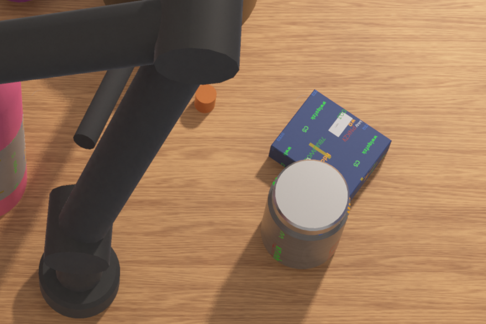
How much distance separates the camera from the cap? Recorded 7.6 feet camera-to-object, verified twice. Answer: 7.6 feet
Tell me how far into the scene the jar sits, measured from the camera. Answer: 7.1 feet
